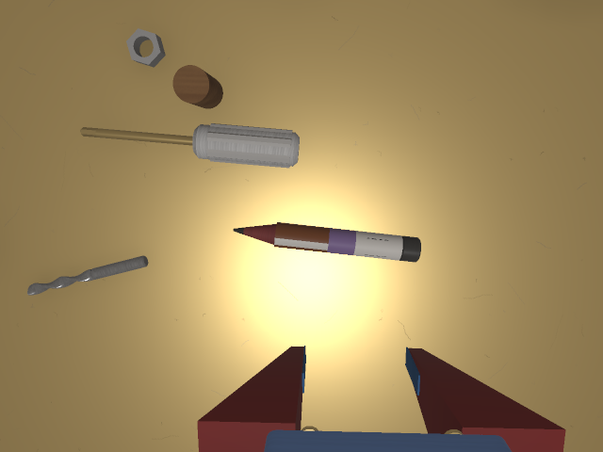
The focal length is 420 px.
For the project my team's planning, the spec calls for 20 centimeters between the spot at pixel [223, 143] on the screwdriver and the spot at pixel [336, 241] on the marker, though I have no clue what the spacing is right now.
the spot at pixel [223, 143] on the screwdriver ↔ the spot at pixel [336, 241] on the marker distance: 10 centimeters
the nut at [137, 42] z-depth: 27 centimeters
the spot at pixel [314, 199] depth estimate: 29 centimeters
